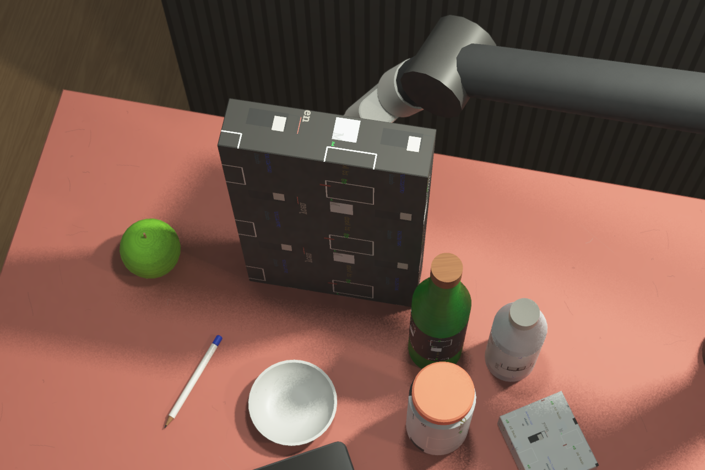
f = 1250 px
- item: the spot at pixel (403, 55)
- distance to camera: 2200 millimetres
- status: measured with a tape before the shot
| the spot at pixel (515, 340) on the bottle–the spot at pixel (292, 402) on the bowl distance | 295 millimetres |
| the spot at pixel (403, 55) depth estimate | 2200 millimetres |
